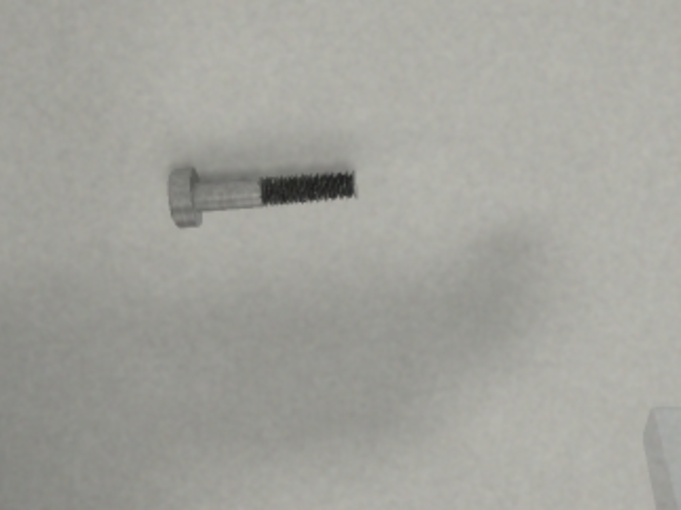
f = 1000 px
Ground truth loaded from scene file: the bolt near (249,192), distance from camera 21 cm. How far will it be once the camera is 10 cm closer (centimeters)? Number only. 11
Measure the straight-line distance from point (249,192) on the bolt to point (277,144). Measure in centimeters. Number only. 1.2
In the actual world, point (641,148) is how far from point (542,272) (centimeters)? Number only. 4.1
